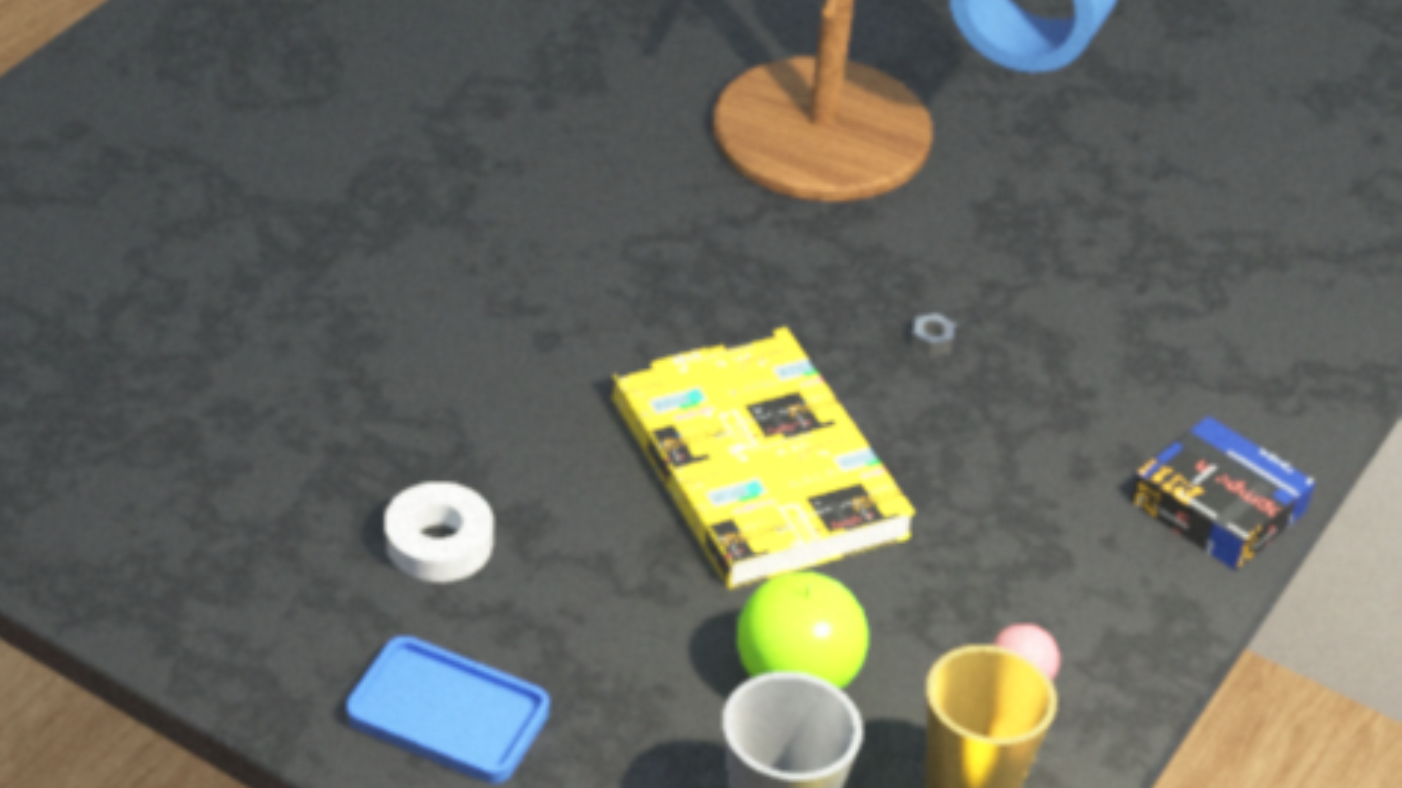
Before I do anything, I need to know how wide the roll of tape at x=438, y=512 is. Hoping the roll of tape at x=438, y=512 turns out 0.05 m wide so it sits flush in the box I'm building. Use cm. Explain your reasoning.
Distance from the camera ≈ 166.3 cm
Edge pixels: (388, 532), (488, 532)
Span in the image = 488 - 388 = 100 px
Focal length ≈ 2700 px
Physical span = distance from the camera * span in the image / focal length = 166.3 * 100 / 2700 = 6.2 cm
